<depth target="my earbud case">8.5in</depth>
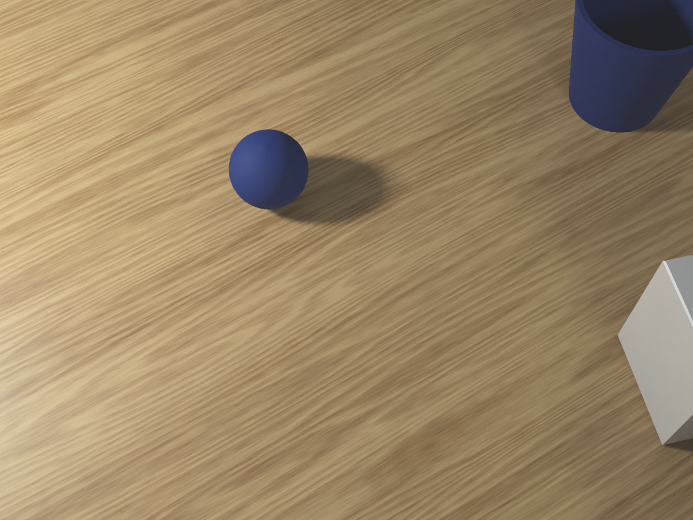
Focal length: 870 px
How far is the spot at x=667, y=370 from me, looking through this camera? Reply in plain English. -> The spot at x=667, y=370 sits 15.2in from the camera.
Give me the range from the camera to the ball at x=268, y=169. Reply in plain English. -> In camera coordinates, the ball at x=268, y=169 has a depth of 17.5in.
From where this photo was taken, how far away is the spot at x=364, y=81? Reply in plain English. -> Seen from the camera, the spot at x=364, y=81 lies at a depth of 20.5in.
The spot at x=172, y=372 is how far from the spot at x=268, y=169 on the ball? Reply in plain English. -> The 3D distance between the spot at x=268, y=169 on the ball and the spot at x=172, y=372 comes to 4.5in.
